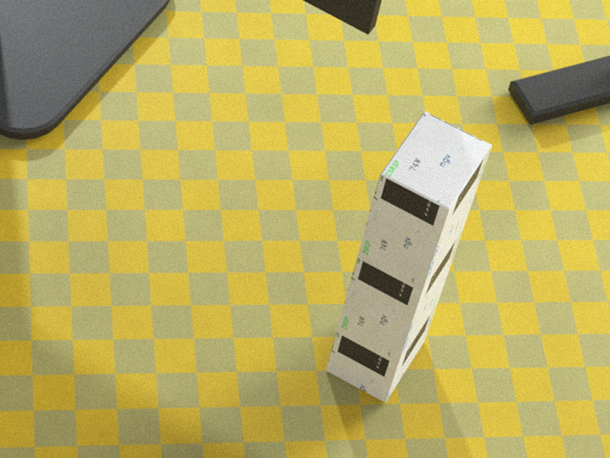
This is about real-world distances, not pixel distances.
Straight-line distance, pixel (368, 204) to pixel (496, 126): 11 centimeters.
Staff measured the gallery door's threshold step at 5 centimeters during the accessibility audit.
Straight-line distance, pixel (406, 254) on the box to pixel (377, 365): 10 centimeters.
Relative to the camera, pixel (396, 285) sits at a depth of 100 centimeters.
